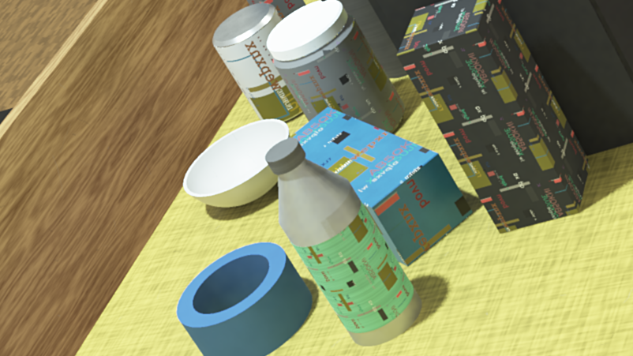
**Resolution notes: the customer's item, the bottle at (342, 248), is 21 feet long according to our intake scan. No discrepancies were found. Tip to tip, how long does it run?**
Roughly 0.6 feet. The 21 feet figure must have the wrong number or unit.

